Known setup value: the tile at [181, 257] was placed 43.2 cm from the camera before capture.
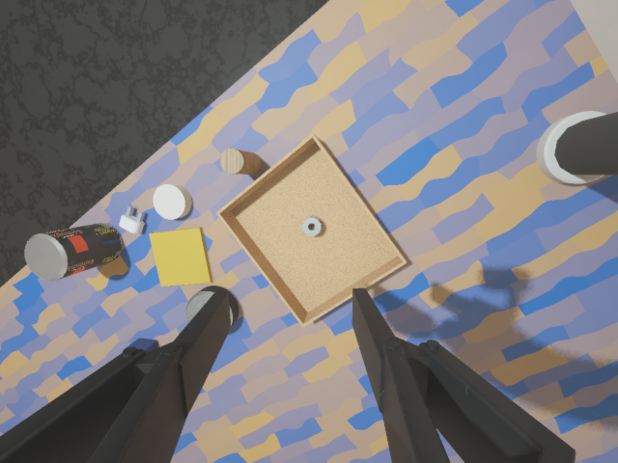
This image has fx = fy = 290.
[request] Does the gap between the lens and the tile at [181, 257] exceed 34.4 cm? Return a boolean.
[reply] True
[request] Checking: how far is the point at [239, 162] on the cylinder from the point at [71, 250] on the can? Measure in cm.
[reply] 25.3
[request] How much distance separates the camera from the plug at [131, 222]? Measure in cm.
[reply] 42.2
